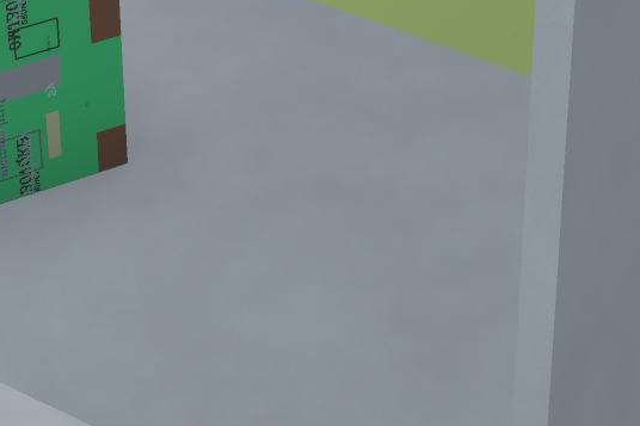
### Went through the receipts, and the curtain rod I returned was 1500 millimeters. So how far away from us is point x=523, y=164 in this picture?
Its depth is about 827 millimeters.

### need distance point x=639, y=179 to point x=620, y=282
Roughly 28 millimeters in a straight line.

